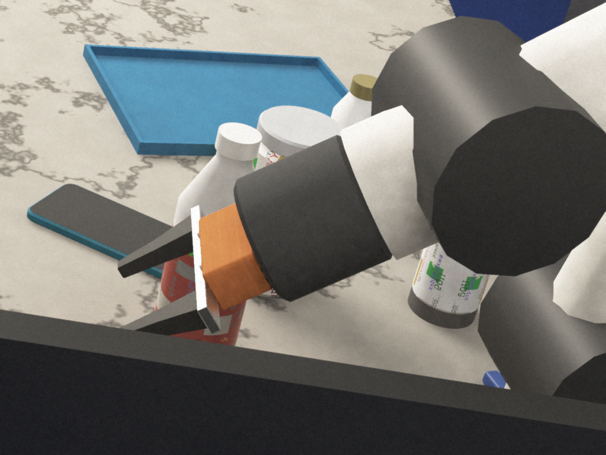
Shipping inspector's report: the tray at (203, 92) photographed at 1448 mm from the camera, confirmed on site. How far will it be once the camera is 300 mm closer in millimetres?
It works out to 1148 mm.
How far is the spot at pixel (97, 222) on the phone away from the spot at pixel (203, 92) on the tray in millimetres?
I get 320 mm.
